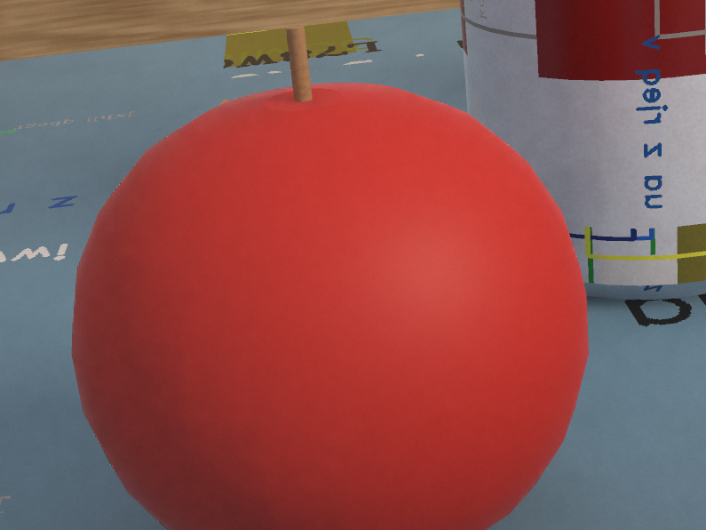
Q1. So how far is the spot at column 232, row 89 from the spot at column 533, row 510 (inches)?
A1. 11

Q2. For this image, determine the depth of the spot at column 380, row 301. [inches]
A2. 6

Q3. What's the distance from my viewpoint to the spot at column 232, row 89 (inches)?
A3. 17.8

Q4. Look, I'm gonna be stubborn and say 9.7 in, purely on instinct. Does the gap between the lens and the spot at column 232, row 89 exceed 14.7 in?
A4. yes

